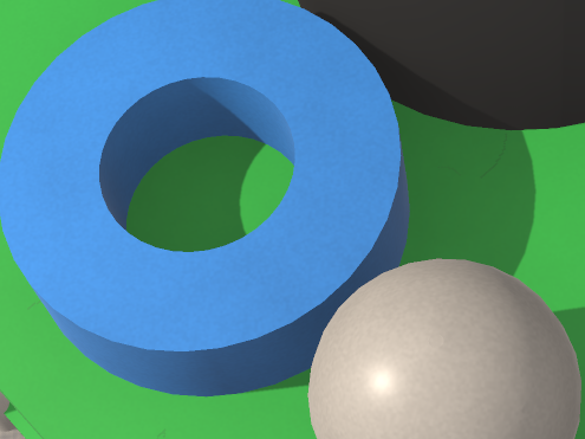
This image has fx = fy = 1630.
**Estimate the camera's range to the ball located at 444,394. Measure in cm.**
around 21.8 centimetres

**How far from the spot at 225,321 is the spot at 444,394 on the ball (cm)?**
around 4.5 centimetres

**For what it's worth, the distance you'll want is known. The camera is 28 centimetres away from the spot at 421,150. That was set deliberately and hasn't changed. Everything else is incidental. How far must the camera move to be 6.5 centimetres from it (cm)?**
21.5 centimetres

